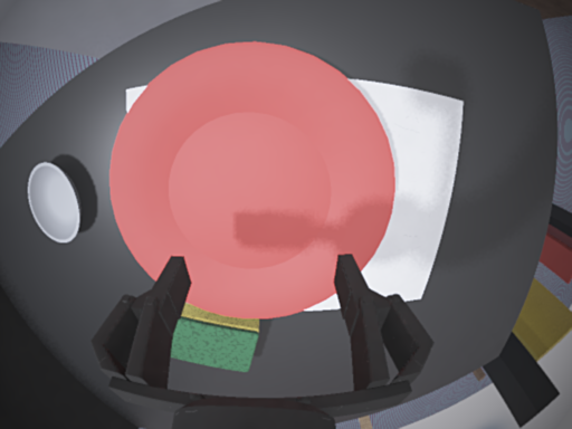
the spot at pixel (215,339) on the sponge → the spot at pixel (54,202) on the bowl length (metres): 0.216
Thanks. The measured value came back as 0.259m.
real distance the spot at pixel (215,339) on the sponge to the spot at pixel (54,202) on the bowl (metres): 0.259
